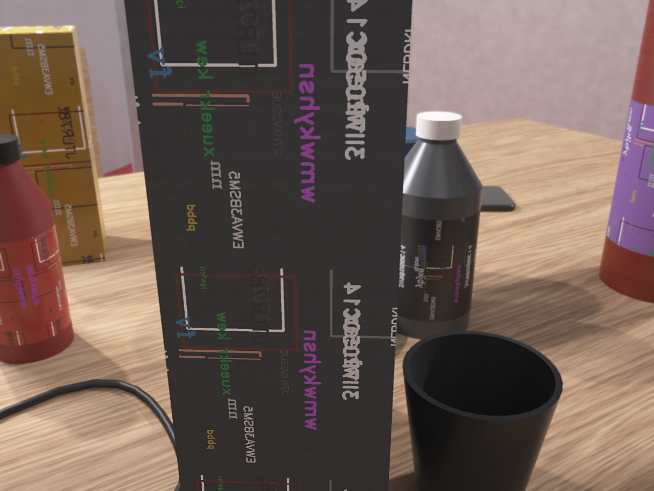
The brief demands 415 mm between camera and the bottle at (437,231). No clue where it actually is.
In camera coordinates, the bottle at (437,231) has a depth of 427 mm.
